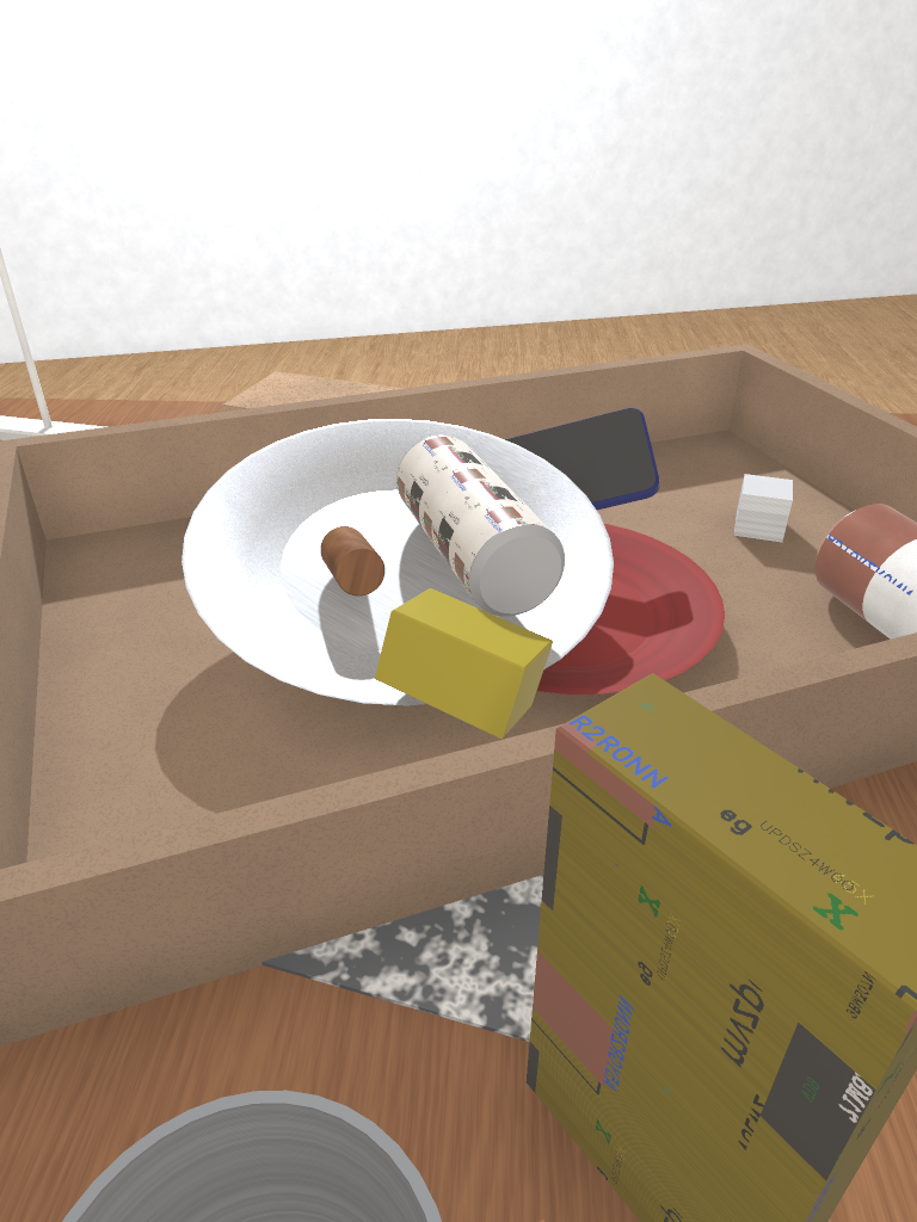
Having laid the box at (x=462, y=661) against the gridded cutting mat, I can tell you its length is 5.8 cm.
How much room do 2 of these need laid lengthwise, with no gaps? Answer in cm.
11.6 cm

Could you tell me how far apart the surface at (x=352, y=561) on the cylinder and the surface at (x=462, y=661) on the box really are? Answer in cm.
8.4 cm

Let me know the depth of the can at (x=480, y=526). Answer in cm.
33.1 cm

